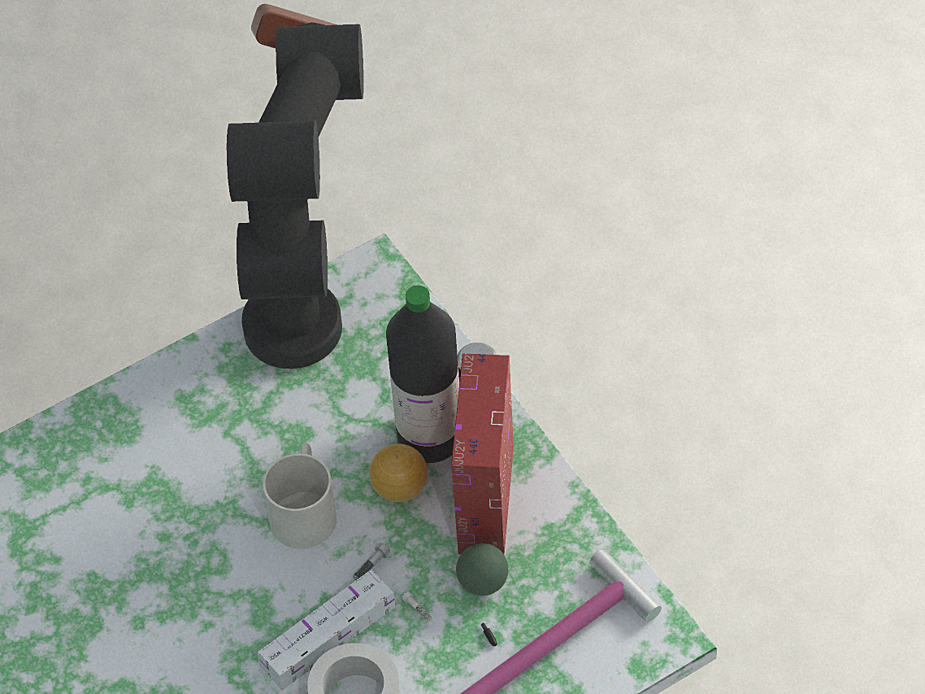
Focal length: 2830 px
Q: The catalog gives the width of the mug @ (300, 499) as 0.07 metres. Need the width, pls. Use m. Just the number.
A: 0.07
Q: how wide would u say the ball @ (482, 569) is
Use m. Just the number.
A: 0.05
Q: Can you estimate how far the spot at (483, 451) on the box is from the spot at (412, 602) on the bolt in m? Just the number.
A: 0.2
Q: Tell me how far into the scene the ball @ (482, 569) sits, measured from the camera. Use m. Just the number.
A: 2.88
